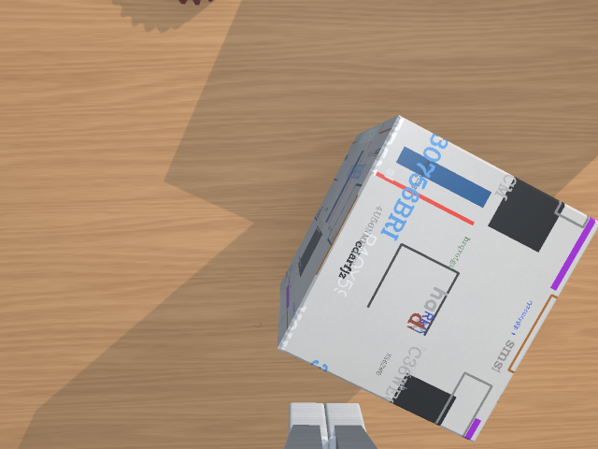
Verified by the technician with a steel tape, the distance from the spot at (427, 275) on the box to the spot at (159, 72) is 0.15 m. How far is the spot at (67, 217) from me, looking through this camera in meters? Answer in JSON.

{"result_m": 0.22}

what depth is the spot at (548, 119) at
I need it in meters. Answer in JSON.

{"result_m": 0.221}

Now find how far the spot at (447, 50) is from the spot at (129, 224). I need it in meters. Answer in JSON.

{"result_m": 0.167}

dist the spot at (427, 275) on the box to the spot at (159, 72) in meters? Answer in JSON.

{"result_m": 0.15}

